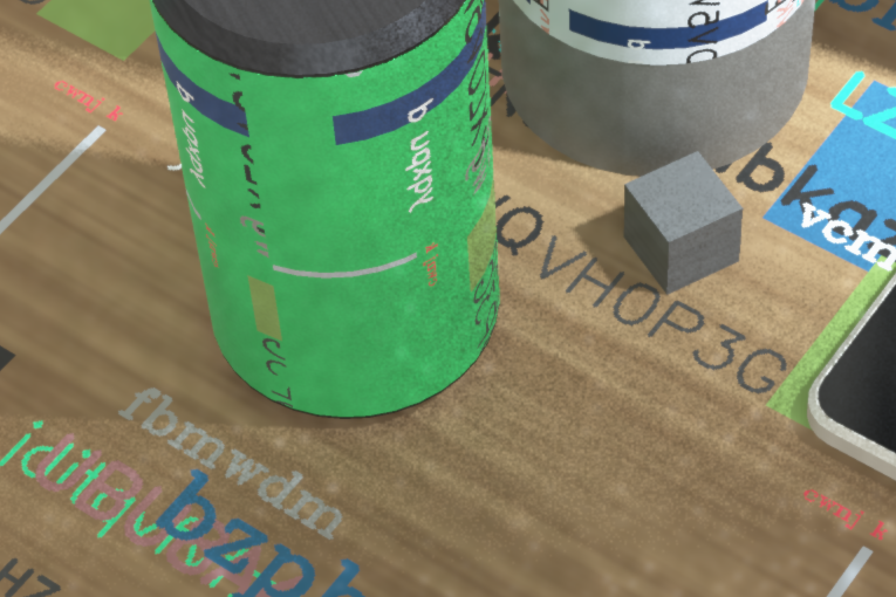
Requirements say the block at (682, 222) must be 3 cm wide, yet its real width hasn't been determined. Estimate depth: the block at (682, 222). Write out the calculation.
Real span ~ 2.8 cm
Edges: (630, 246), (735, 197)
Span in pixels = sqrt((735 - 630)**2 + (246 - 197)**2) = 116 px
Focal length ~ 2710 px
Depth = focal length * real span / span in pixels = 2710 * 2.8 / 116 = 65.4 cm
